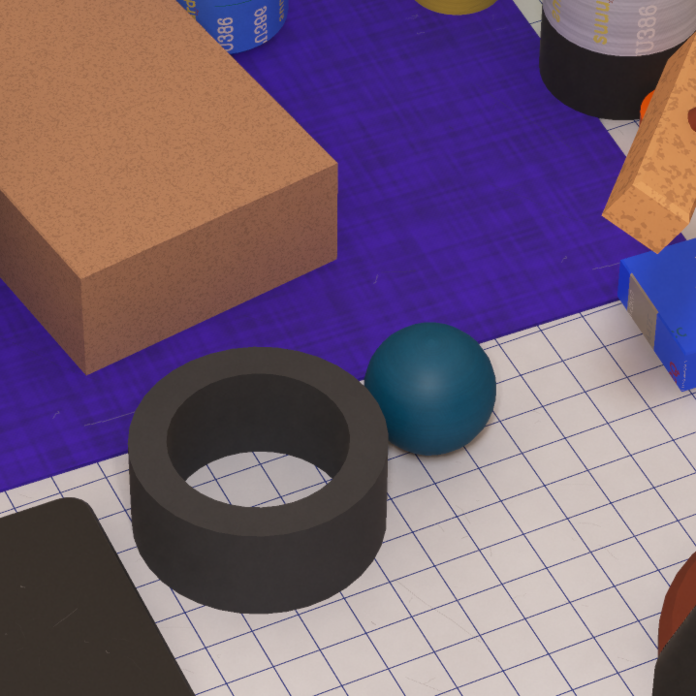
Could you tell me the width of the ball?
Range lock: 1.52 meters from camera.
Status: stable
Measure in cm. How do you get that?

Distance = 152.0 cm (your figure)
Endpoints: (381, 410), (490, 362)
Size in the image = √((490 - 381)² + (410 - 362)²) = 119 px
Focal length ≈ 3800 px
Actual size = distance · size in the image / focal length = 152.0 · 119 / 3800 = 4.8 cm
